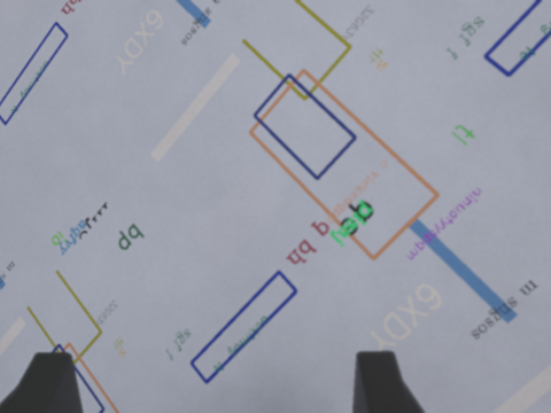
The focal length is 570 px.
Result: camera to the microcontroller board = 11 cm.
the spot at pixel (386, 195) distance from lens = 11.4 cm
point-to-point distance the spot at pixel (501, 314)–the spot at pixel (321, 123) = 5 cm
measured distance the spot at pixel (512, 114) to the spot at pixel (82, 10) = 10.5 cm
